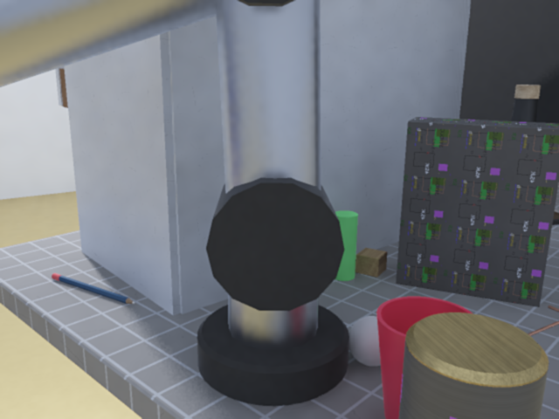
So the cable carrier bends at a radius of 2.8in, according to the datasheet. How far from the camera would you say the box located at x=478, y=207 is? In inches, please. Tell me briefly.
Approximately 22.8in.
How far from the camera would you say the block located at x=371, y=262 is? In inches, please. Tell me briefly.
I'd estimate 25.8in.
